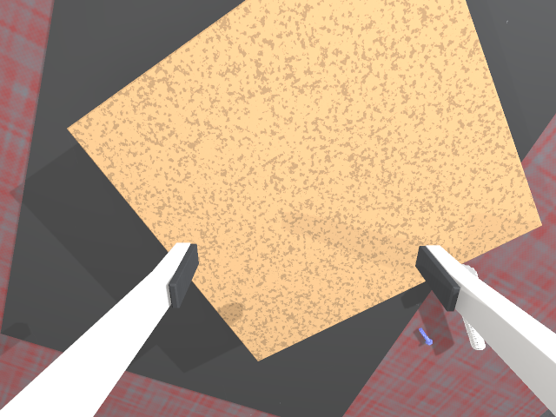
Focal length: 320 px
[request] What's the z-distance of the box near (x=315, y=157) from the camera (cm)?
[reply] 16.1 centimeters
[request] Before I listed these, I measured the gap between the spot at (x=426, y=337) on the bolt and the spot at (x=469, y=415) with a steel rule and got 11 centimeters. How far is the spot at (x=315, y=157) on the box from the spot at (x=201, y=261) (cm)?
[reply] 8.6 centimeters
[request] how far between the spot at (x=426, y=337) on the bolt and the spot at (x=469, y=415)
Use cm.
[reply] 11 centimeters
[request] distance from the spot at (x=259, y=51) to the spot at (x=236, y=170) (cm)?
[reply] 5.6 centimeters
